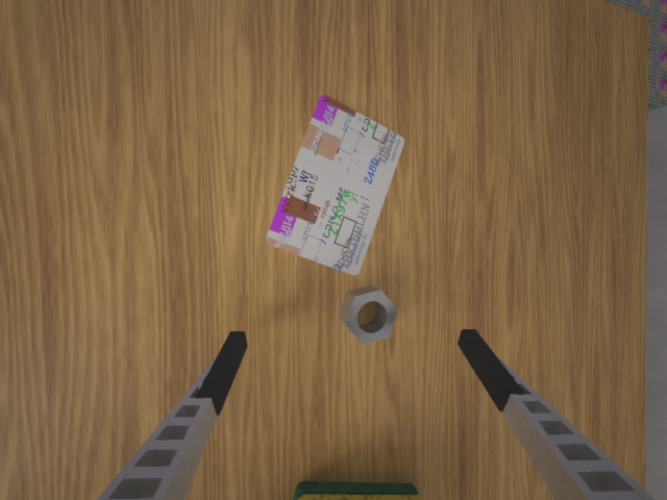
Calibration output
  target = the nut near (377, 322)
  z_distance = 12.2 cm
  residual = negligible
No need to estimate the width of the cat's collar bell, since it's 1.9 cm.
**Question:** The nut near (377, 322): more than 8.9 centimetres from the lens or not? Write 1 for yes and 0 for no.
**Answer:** 1

